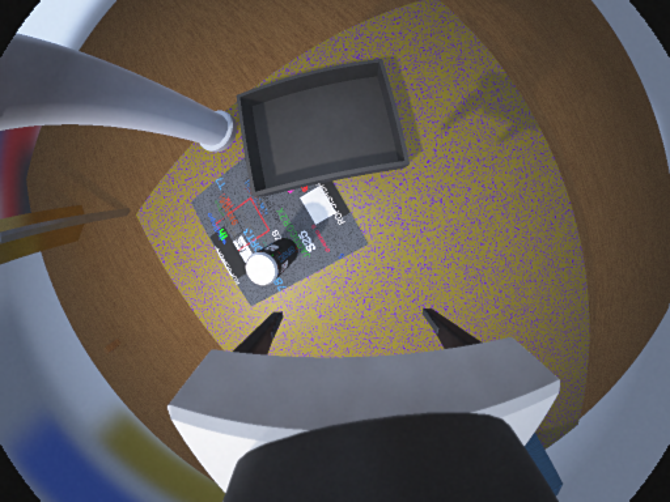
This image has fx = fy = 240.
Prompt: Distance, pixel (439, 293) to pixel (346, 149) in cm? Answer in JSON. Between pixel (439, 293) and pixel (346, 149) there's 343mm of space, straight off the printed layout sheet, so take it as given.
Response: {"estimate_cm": 34.3}

